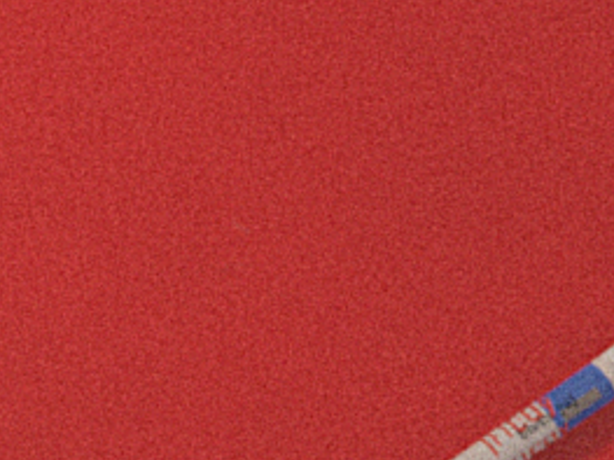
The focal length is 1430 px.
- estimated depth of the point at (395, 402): 33.7 cm
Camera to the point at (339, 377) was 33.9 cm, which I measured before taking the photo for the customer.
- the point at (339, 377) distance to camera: 33.9 cm
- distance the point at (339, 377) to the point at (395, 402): 1.4 cm
